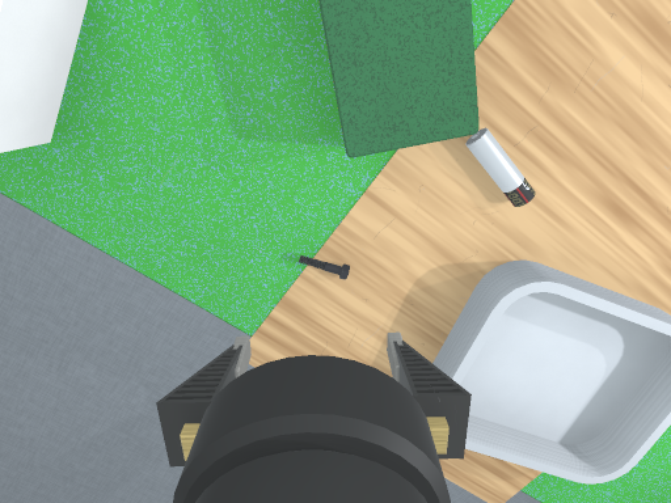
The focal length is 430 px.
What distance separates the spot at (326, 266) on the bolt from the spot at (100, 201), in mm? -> 146
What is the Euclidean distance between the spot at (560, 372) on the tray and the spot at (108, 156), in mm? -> 336
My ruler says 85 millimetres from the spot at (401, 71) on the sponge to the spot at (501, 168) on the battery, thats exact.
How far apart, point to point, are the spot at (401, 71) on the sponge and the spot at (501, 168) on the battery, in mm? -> 85
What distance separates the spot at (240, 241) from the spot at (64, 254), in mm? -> 1072
